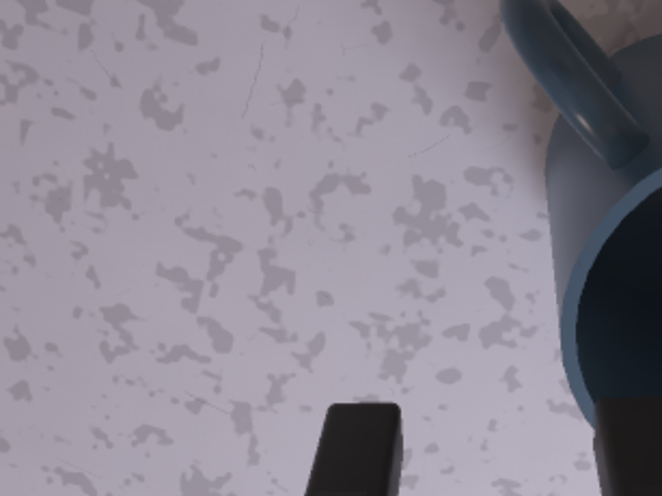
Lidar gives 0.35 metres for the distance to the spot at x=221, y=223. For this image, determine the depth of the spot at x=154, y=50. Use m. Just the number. 0.33
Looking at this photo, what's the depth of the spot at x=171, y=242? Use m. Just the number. 0.36
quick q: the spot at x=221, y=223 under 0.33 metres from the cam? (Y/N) N.
